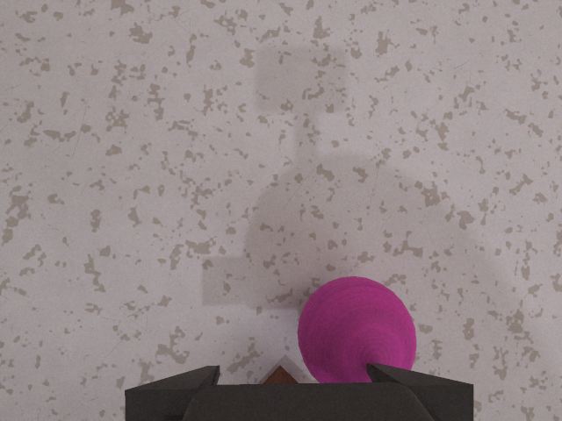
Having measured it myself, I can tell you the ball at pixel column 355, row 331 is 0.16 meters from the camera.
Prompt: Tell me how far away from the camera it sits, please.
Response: 0.16 meters

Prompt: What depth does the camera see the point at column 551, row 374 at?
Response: approx. 0.234 meters

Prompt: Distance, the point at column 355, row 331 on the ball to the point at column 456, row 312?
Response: approx. 0.111 meters

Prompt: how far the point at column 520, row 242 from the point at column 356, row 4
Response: approx. 0.202 meters

